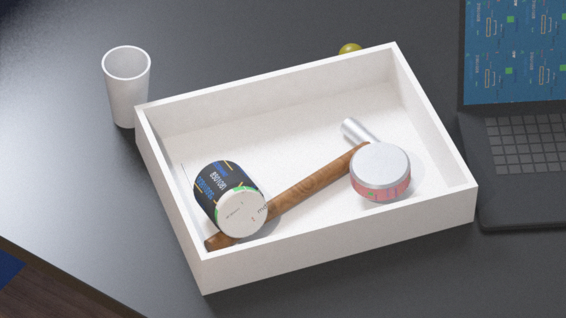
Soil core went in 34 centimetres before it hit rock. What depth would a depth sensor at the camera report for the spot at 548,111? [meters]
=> 2.94
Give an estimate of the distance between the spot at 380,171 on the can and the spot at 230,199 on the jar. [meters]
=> 0.23
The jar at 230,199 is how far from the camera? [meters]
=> 2.69
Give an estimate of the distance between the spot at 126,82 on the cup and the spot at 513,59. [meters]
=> 0.56
